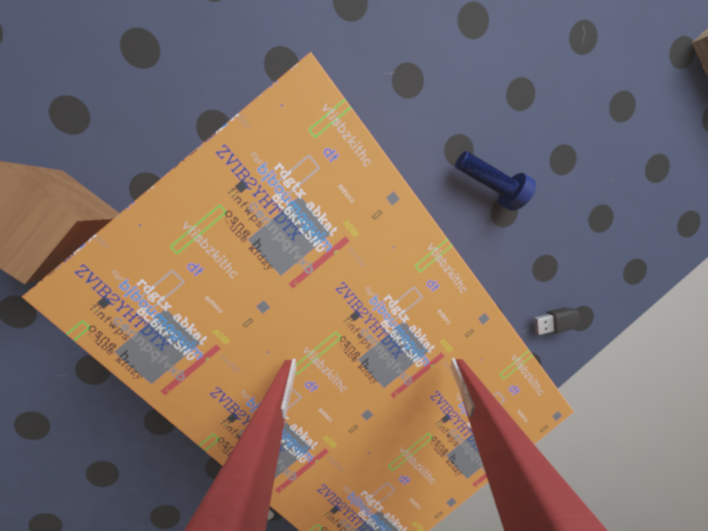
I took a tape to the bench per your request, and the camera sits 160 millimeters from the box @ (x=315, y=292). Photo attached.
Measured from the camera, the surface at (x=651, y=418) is 1302 millimeters away.
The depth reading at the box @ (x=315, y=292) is 160 millimeters.
